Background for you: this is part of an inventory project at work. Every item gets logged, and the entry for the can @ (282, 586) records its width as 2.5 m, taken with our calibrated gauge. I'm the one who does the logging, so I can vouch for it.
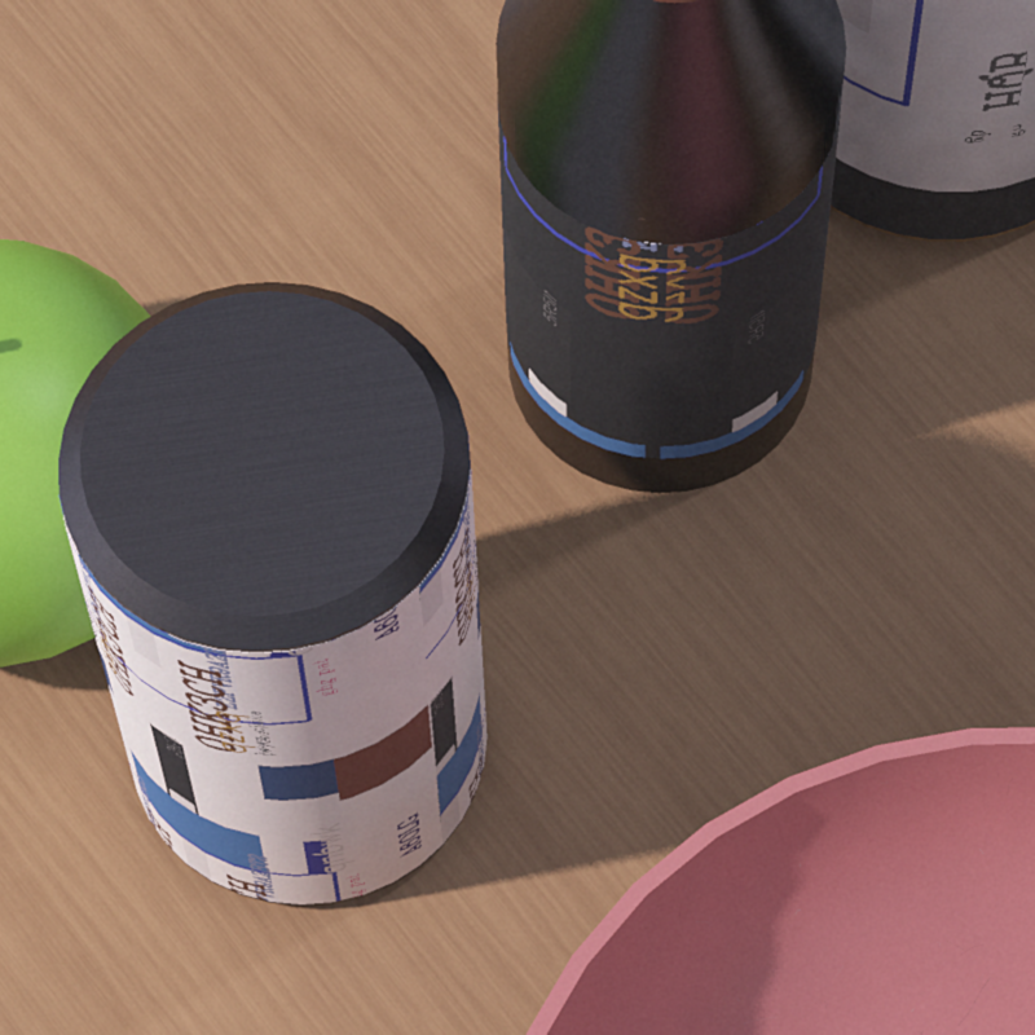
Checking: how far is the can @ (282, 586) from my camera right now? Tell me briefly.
The depth is 24.6 in.
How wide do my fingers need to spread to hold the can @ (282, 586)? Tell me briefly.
Roughly 2.5 in. The 2.5 m figure must have the wrong number or unit.
